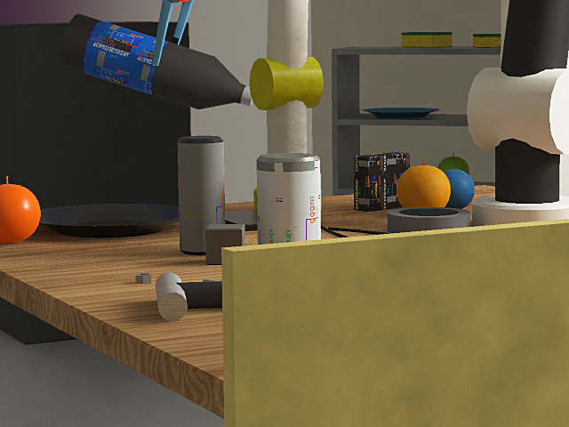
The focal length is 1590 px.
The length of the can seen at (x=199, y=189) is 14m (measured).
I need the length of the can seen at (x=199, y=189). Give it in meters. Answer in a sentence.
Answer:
14m can't be right. It looks like about 0.14m.
